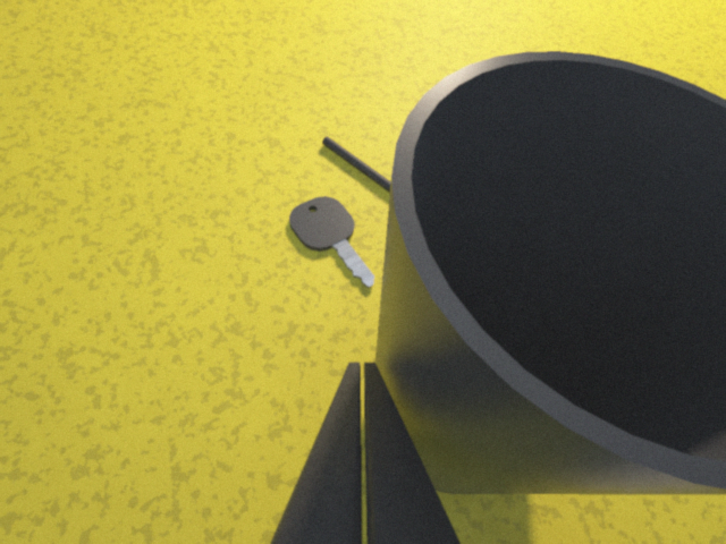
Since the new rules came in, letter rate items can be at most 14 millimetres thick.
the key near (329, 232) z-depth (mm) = 199
